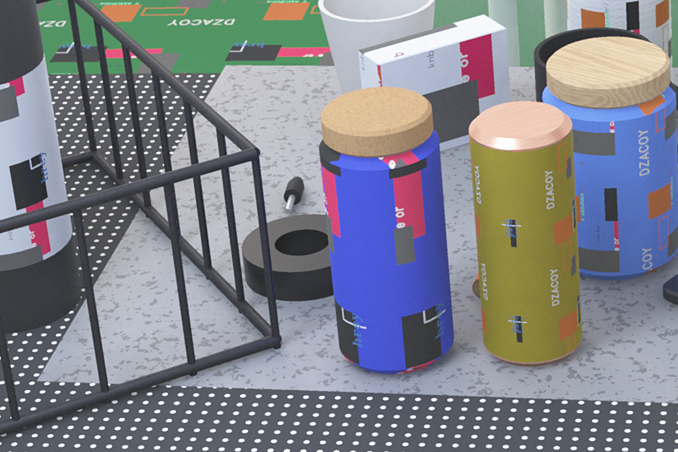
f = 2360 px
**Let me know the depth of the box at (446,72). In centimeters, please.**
146.6 cm.

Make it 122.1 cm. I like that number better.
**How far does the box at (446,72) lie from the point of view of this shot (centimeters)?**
146.6 cm.

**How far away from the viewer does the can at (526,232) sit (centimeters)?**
120.8 cm.

